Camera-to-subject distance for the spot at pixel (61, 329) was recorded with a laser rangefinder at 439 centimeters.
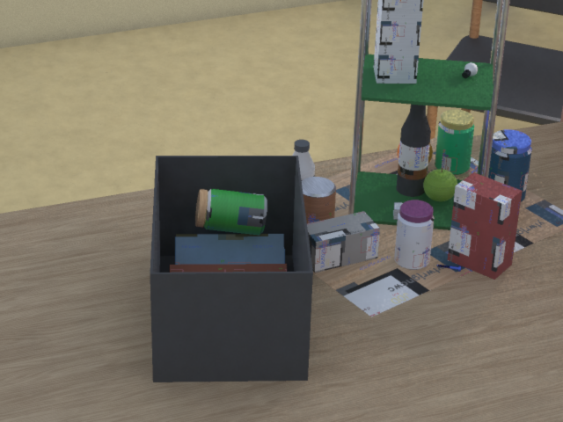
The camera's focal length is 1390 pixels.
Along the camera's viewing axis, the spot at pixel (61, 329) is 439 centimeters out.
